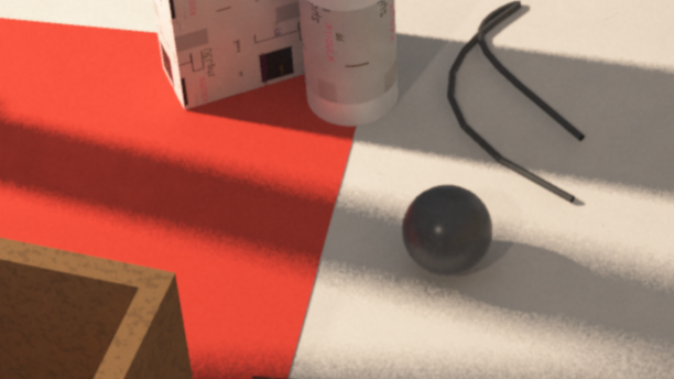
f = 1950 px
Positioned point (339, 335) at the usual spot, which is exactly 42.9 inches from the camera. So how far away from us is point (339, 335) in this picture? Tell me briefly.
Point (339, 335) is at a depth of 42.9 inches.
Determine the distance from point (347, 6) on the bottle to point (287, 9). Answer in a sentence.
Between point (347, 6) on the bottle and point (287, 9), the distance is 2.8 inches.
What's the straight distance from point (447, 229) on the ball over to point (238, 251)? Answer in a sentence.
Measured in 3D, the distance from point (447, 229) on the ball to point (238, 251) is 5.2 inches.
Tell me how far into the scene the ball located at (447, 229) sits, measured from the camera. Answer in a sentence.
The range from the camera to the ball located at (447, 229) is 42.5 inches.
